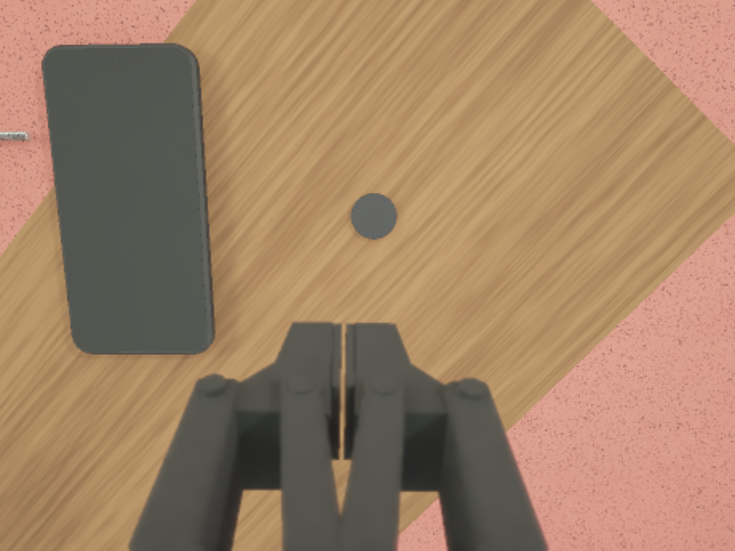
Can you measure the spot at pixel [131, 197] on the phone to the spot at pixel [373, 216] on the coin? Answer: 11.1 cm
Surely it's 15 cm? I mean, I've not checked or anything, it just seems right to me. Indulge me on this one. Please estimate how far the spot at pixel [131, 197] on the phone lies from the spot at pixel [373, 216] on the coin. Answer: 11.1 cm
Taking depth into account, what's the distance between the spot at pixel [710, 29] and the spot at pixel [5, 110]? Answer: 31.9 cm
